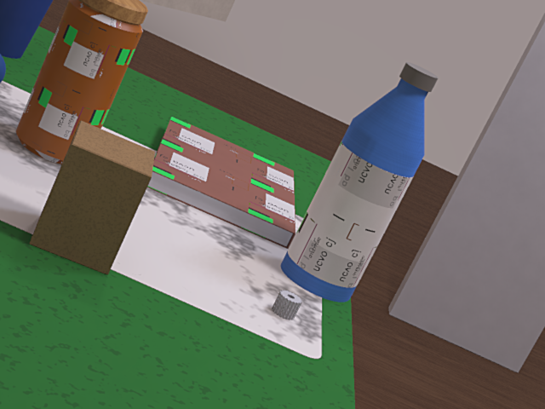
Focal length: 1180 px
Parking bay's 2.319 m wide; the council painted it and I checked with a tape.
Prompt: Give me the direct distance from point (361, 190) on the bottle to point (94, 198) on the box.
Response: about 0.251 m

